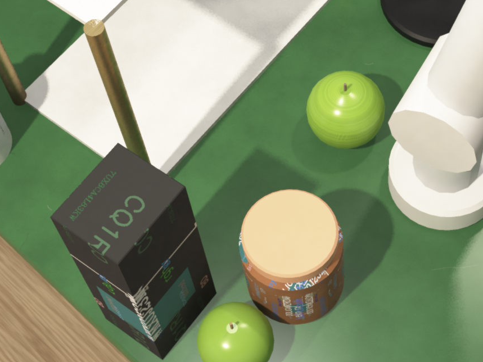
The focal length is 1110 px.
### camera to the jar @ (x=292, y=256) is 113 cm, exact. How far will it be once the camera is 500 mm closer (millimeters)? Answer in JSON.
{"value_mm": 630}

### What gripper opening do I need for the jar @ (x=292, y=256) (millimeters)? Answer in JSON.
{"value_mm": 105}

